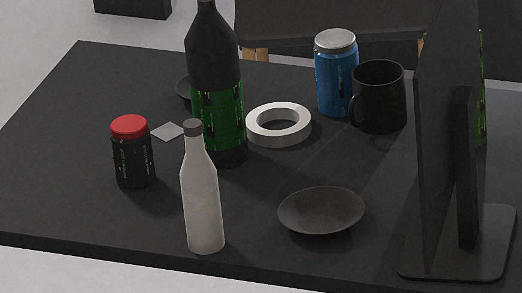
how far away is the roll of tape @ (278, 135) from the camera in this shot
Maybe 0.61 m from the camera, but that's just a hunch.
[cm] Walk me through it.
Physical span ≈ 11.3 cm
Opposite edges: (246, 128), (311, 121)
Span in the image = √((311 - 246)² + (128 - 121)²) = 65 px
Focal length ≈ 2400 px
Distance = focal length × physical span / span in the image = 2400 × 11.3 / 65 = 417.2 cm
